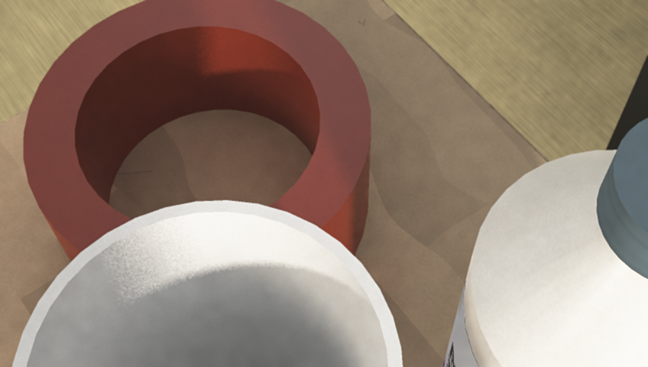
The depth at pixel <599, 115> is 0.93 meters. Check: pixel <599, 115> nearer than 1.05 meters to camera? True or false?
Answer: true
